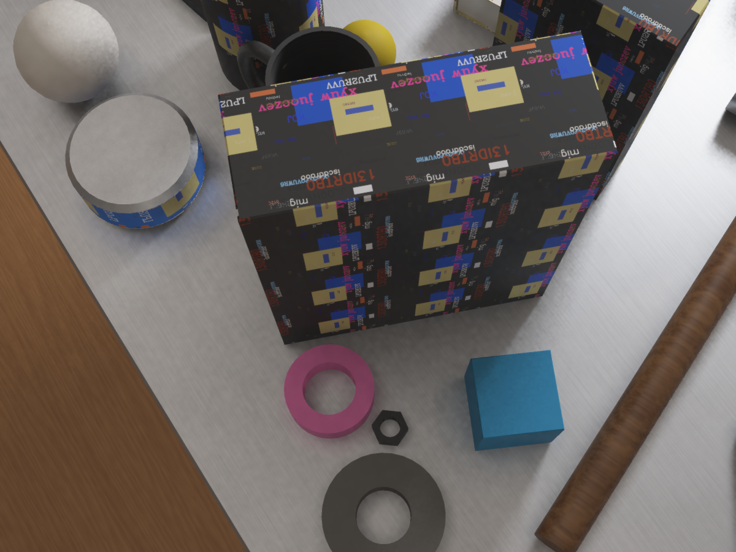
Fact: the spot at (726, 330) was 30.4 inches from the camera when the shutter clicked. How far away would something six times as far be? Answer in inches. 182.4 inches.
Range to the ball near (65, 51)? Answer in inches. About 30.5 inches.
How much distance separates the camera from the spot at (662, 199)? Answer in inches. About 31.9 inches.
